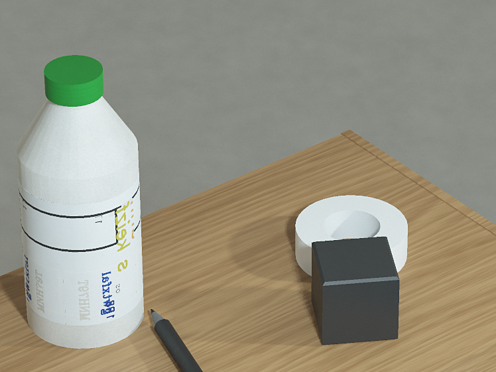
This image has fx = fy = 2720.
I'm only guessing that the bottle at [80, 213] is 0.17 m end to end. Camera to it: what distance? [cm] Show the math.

True span: about 16.0 cm
Edges: (71, 55), (88, 348)
Span in pixels = sqrt((88 - 71)^2 + (348 - 55)^2) = 293 px
Distance = focal length * true span / span in pixels = 2720 * 16.0 / 293 = 148.5 cm
